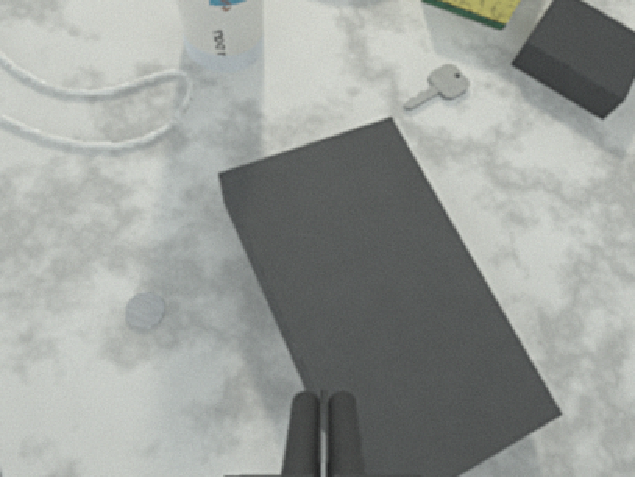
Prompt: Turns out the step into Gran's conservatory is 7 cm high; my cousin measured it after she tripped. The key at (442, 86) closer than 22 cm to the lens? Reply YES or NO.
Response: NO.

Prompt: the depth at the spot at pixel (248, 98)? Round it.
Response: 30 cm.

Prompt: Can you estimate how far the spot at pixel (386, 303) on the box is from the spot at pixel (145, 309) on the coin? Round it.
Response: 12 cm.

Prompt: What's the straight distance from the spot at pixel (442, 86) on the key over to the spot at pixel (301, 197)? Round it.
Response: 15 cm.

